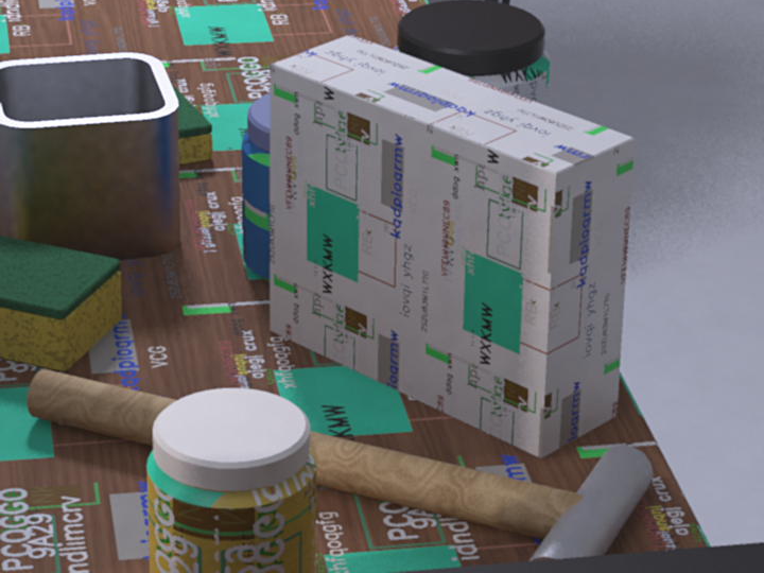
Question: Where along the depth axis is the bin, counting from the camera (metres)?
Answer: roughly 1.461 meters

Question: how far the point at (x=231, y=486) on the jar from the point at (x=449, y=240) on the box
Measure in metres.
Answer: roughly 0.244 meters

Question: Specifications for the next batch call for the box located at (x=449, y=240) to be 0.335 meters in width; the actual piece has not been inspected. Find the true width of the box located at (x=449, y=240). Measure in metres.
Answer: roughly 0.205 meters

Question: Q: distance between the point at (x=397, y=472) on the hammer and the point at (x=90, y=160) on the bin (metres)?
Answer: roughly 0.32 meters

